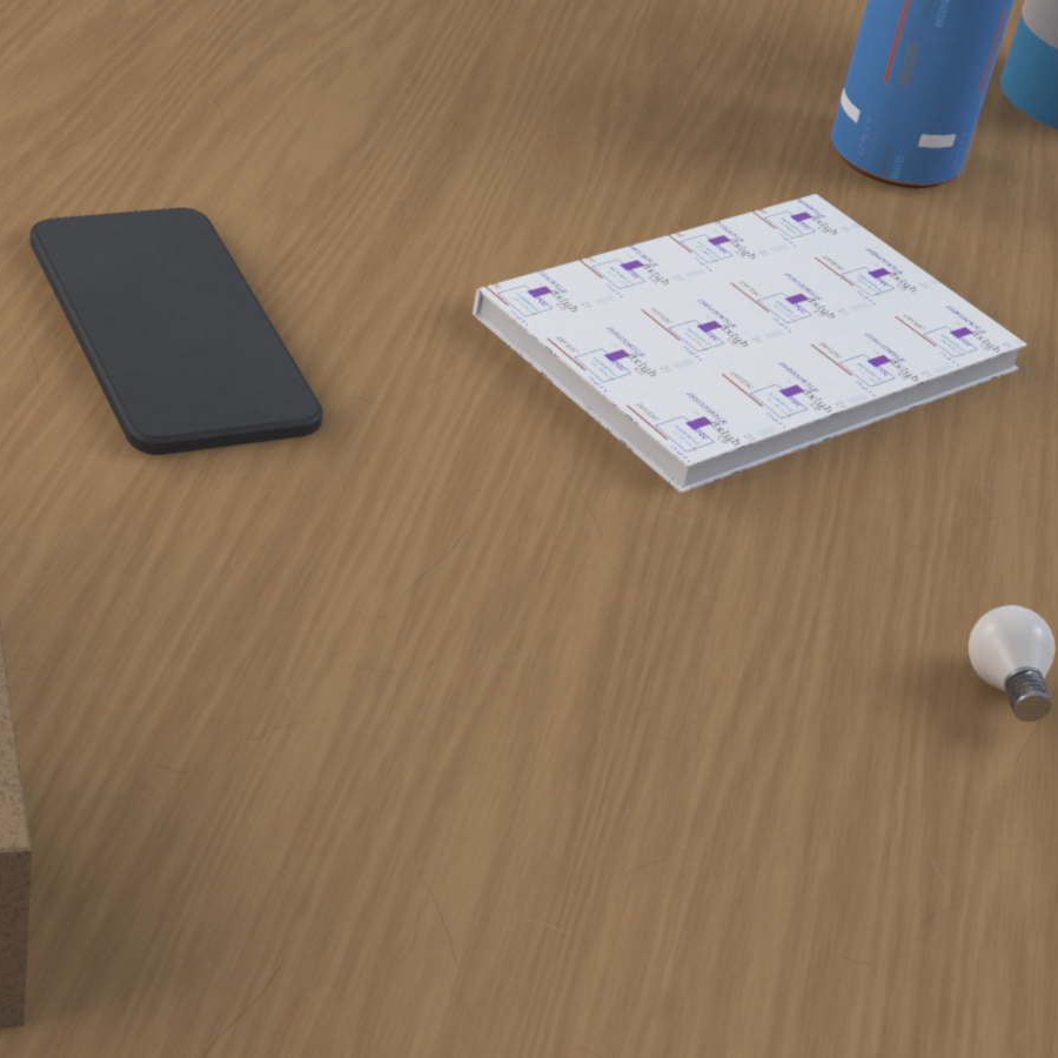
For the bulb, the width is 1 inch.
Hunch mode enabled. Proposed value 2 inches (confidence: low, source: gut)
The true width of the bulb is 1 inch.
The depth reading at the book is 38 inches.
